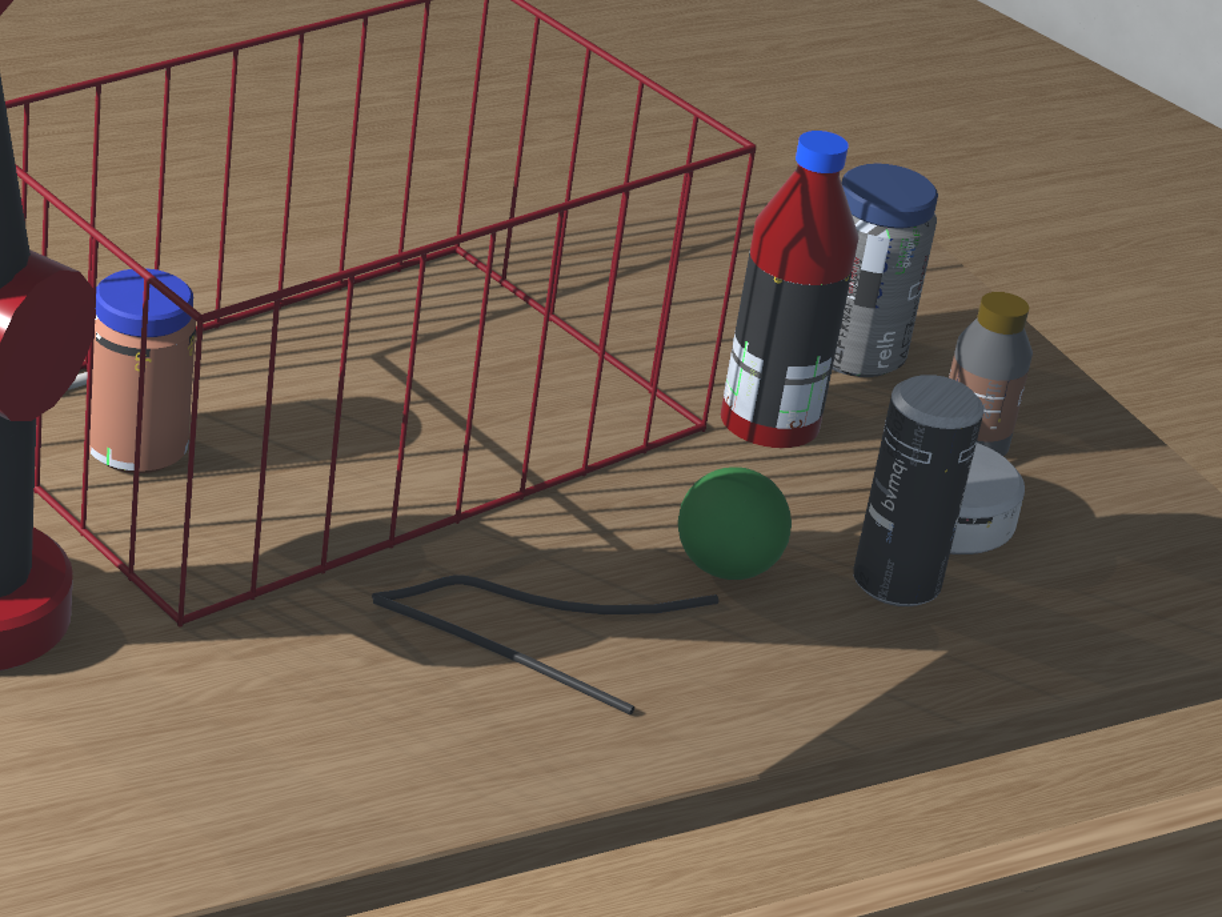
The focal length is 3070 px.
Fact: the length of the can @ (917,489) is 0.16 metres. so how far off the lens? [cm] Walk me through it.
True size ≈ 16.0 cm (given)
Edge pixels: (889, 604), (943, 377)
Apparent size = √((943 − 889)² + (604 − 377)²) = 233 px
Distance from the camera = focal length × true size ÷ apparent size = 3070 × 16.0 ÷ 233 = 210.8 cm
